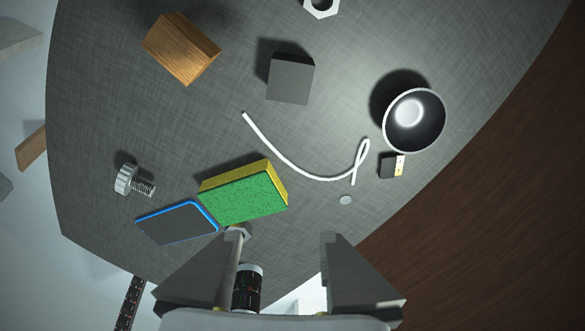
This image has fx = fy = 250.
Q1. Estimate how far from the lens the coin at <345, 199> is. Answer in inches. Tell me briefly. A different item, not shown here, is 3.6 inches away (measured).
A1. About 14 inches from the camera.

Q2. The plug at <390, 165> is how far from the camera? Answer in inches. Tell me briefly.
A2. I'd estimate 12 inches.

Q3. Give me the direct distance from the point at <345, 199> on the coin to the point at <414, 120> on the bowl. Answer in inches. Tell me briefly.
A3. roughly 6 inches

